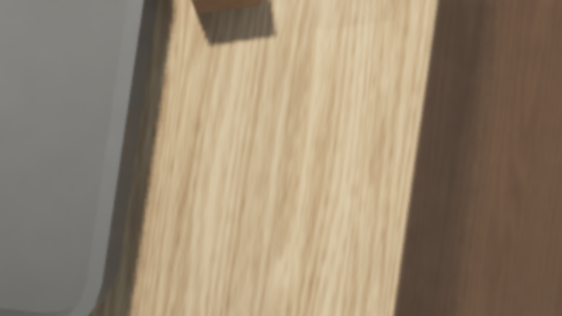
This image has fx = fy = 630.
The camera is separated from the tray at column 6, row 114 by 37 centimetres.
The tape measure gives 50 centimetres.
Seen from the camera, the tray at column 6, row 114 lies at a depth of 50 centimetres.
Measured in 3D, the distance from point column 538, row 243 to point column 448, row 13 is 73.1 centimetres.
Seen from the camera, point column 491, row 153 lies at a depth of 181.1 centimetres.
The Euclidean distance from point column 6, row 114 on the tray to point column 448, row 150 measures 147.9 centimetres.
